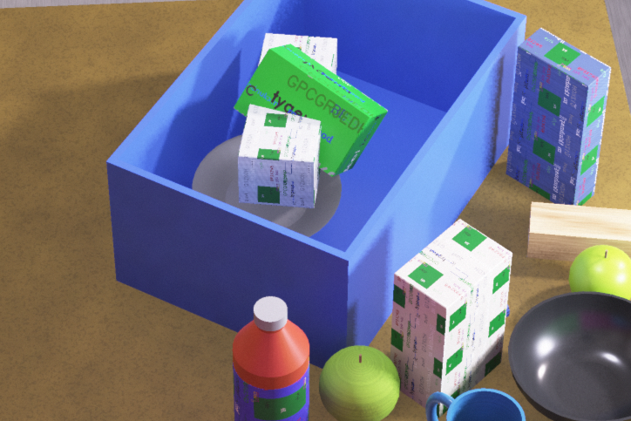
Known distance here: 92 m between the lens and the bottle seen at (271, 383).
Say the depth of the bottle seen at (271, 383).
About 2.13 m, going by the photo. Is 92 m a typo?
